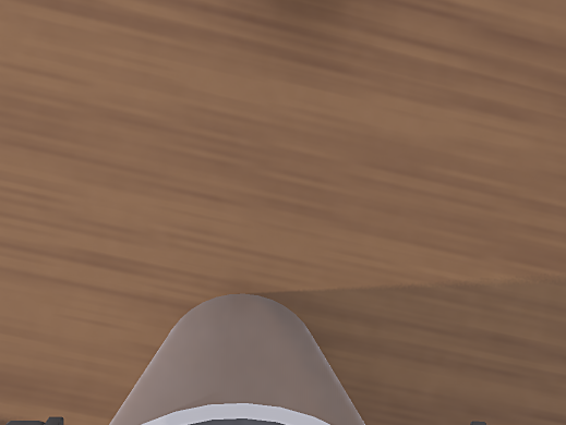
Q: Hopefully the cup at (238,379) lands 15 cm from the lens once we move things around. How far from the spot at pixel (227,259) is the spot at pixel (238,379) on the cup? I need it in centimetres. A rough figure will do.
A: The distance is about 7 cm.
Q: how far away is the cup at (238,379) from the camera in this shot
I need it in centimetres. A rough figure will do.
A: Depth: 12 cm.
